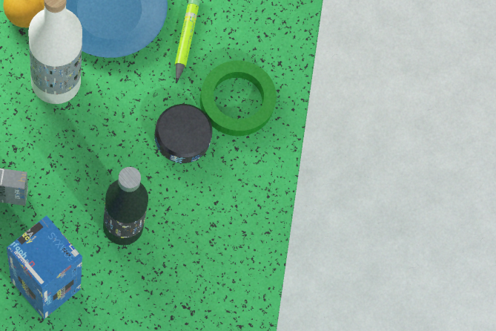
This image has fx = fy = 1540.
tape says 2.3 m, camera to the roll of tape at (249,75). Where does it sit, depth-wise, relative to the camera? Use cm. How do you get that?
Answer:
Depth ≈ 230.0 cm (your figure)
Answer: 230.0 cm
